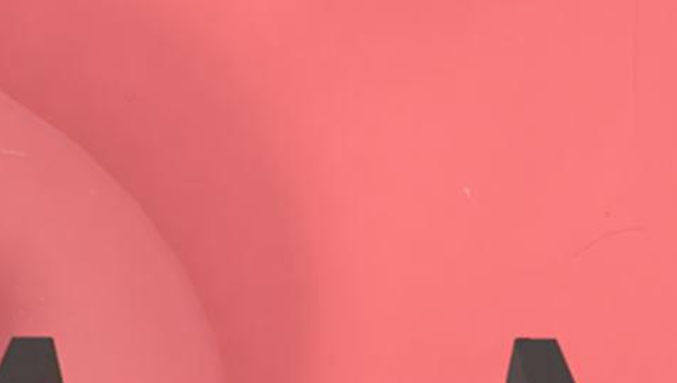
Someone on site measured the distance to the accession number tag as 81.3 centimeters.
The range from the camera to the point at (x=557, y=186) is 22.6 centimeters.
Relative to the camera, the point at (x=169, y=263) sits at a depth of 18.3 centimeters.
